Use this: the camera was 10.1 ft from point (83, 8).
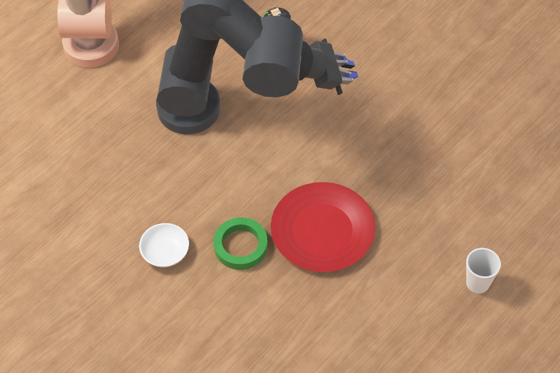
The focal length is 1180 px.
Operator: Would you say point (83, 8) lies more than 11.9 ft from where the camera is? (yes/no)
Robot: no
